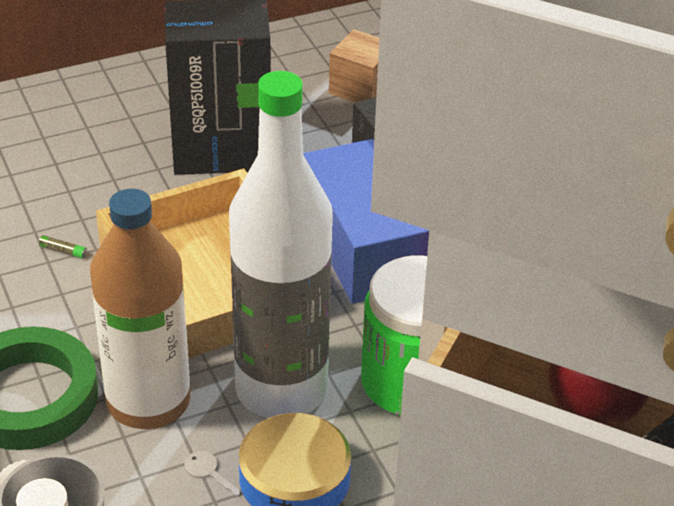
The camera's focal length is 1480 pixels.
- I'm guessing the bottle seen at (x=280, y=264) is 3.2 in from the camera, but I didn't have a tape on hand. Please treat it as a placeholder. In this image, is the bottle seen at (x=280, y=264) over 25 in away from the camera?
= yes
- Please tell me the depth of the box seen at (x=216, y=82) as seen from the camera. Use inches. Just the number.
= 52.8
